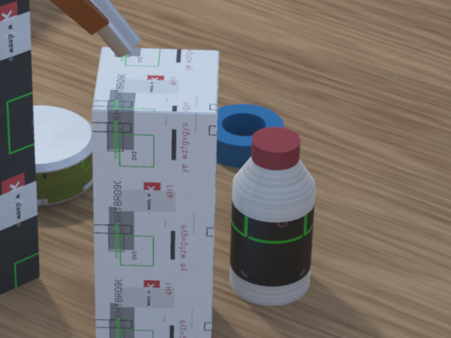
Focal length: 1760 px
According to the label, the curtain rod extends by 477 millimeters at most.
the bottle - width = 51 millimeters
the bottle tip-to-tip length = 116 millimeters
